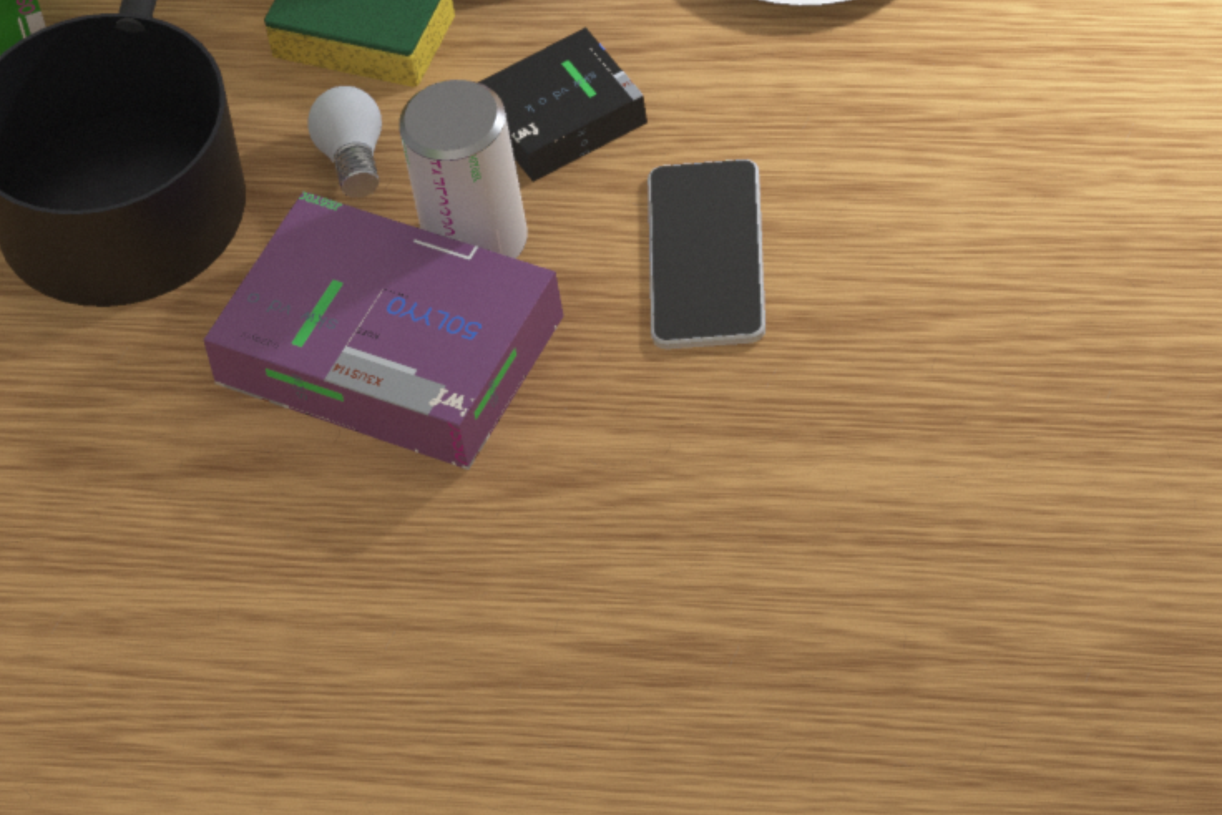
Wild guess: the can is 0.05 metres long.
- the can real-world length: 0.1 metres
